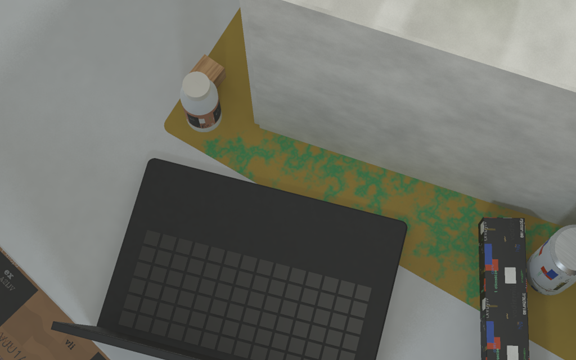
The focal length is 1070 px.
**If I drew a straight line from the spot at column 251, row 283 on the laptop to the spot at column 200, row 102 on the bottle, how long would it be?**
approximately 0.211 m

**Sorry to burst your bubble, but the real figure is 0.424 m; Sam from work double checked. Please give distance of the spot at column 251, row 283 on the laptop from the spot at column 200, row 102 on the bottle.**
0.424 m

